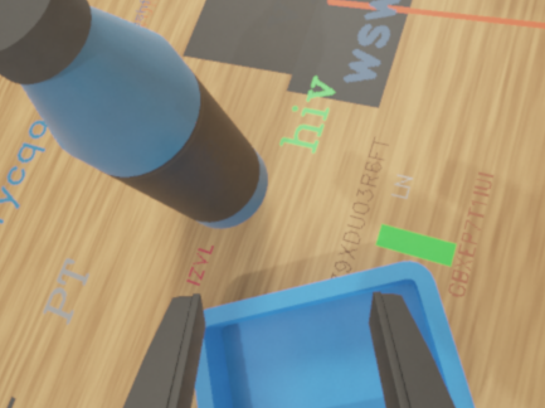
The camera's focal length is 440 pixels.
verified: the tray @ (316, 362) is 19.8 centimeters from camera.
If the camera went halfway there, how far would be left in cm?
9.9 cm
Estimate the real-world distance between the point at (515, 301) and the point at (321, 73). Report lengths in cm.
Approx. 14.8 cm
